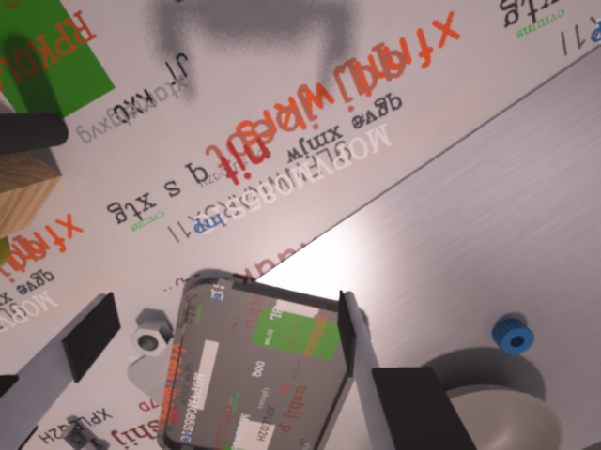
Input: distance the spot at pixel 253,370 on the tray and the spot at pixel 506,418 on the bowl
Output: roughly 24.4cm
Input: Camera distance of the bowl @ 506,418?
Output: roughly 29.7cm
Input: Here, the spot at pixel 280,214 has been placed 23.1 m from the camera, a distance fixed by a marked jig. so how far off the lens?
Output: It looks closer to 23.1cm, so I'd double-check that 23.1 m.
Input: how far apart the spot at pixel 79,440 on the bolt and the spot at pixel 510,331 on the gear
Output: roughly 39.2cm
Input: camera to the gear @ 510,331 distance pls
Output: roughly 25.2cm
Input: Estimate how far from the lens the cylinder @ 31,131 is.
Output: roughly 17.8cm
